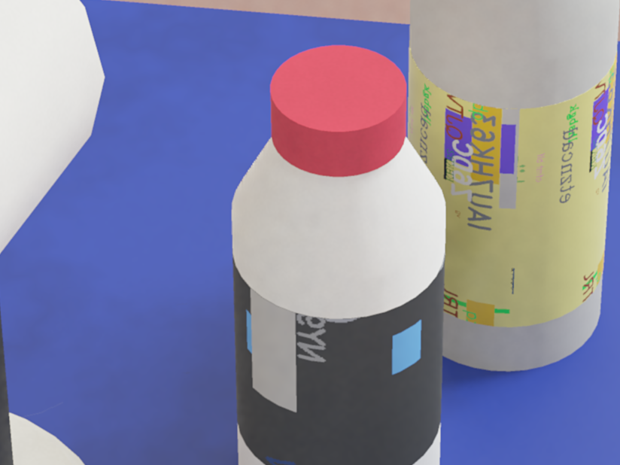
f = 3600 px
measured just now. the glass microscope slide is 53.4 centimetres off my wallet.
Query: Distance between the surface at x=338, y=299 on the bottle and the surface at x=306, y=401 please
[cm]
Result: I get 3.3 centimetres.
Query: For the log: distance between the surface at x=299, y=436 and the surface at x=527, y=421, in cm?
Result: 7.2 centimetres or so.
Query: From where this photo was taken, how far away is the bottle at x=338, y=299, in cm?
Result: 80.3 centimetres, roughly.
